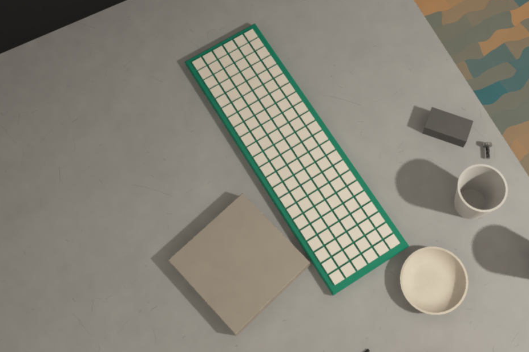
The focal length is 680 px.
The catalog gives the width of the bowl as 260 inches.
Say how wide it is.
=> That 260 inches doesn't fit this picture. I'd estimate 4 inches.
